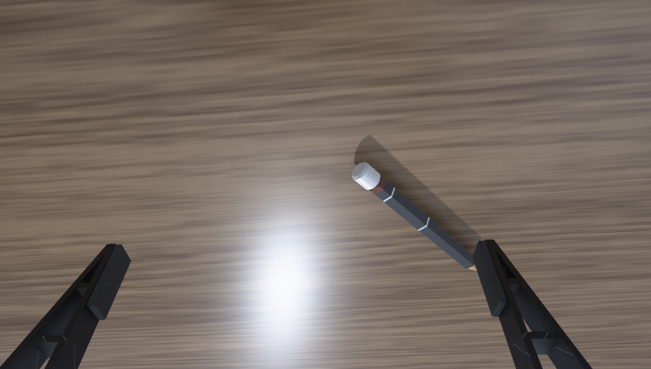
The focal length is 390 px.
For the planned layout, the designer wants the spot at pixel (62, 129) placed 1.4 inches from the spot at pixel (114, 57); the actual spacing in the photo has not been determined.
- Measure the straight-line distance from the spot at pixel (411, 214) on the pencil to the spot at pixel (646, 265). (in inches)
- Around 6.1 inches.
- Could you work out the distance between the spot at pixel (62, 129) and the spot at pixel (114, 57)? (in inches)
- Around 1.8 inches.
